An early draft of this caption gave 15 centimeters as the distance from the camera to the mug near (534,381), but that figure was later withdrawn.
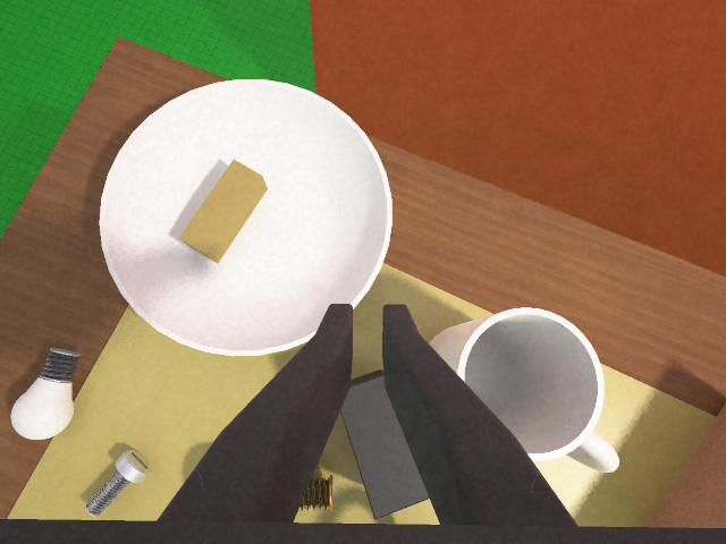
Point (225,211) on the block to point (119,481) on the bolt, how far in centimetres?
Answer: approx 17 centimeters
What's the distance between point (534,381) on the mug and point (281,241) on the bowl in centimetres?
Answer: approx 18 centimeters
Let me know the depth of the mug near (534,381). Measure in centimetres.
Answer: It's roughly 27 centimeters from the lens.
